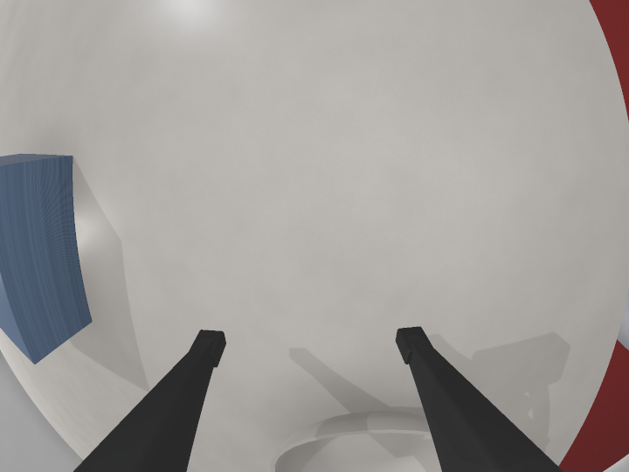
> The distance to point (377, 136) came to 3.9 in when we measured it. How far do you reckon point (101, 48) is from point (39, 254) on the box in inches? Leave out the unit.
5
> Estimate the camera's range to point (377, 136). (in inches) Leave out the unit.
3.9
